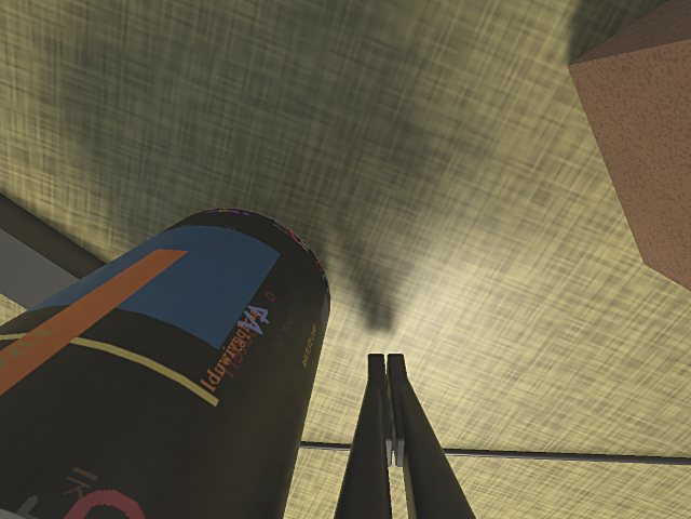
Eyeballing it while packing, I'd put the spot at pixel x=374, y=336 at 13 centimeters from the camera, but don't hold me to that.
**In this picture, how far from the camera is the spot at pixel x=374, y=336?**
Approx. 15 centimeters.

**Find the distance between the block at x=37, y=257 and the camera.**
Approx. 13 centimeters.

